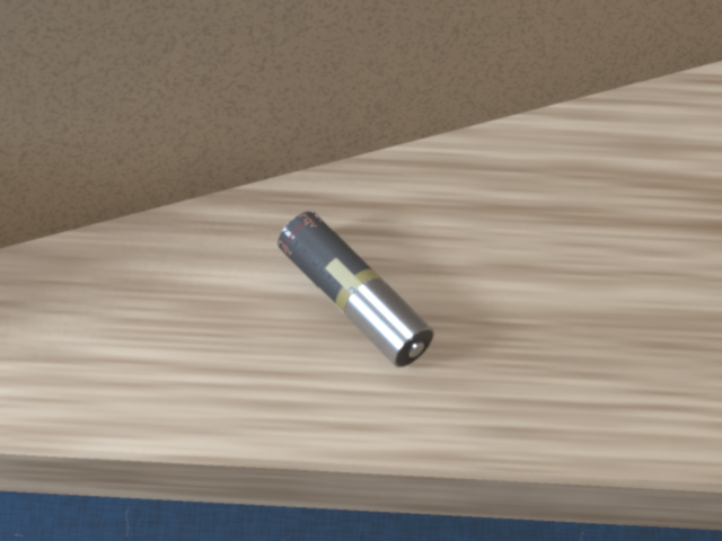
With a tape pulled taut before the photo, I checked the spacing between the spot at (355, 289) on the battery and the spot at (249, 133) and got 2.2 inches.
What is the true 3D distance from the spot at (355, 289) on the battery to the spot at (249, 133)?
2.2 inches.

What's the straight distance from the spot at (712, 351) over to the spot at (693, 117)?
About 3.3 inches.

